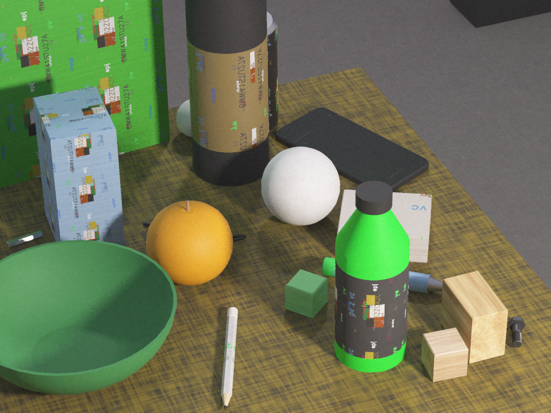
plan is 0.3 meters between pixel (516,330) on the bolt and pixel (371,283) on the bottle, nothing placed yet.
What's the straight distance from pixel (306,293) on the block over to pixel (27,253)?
0.25 meters
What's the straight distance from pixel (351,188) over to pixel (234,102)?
0.15 meters
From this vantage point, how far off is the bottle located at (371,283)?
1.42 meters
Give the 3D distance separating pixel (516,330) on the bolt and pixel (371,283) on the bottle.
0.16 meters
